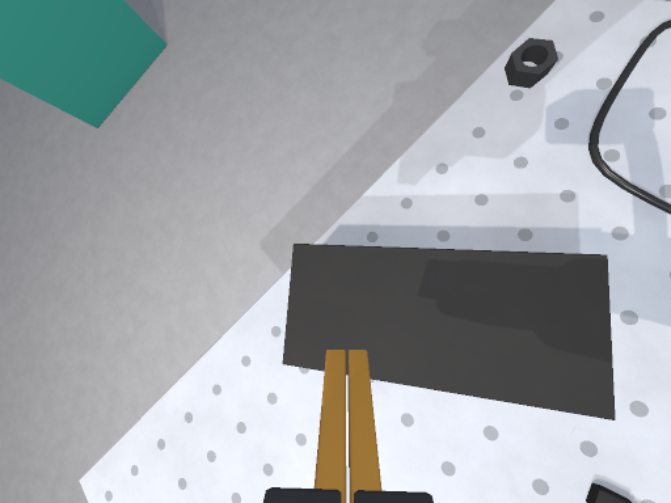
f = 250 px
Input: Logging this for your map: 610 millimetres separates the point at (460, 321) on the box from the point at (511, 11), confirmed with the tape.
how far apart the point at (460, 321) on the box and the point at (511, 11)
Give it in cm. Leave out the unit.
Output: 61
